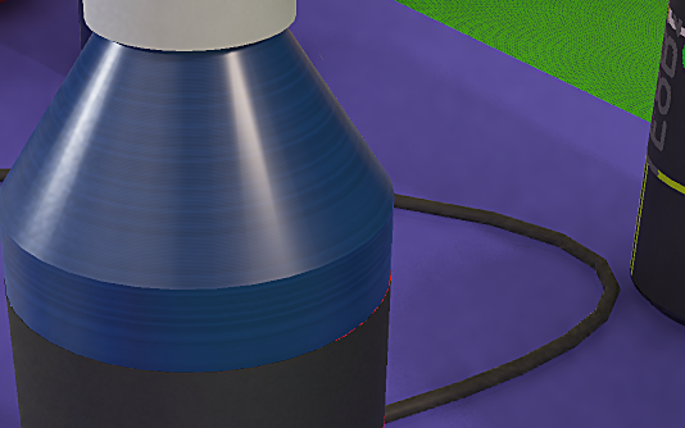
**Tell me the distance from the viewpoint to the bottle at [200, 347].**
194 millimetres.

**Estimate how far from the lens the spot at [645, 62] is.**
2874 millimetres.

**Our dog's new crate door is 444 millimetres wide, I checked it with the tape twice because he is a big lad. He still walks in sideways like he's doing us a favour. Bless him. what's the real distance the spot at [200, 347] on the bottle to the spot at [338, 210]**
27 millimetres.

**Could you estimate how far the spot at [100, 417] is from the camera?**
202 millimetres.

